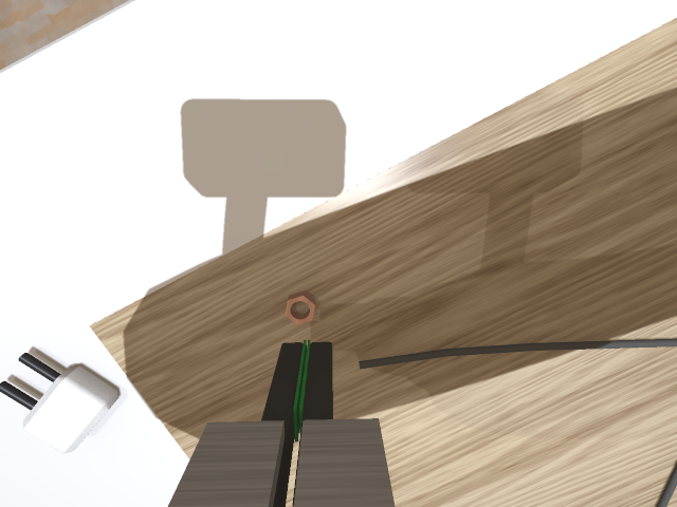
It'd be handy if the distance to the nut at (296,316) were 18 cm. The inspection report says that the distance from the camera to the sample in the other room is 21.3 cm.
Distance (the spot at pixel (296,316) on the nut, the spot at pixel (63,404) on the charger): 11.1 cm
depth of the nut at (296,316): 17.7 cm
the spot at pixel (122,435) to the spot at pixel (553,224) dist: 23.6 cm
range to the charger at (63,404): 17 cm
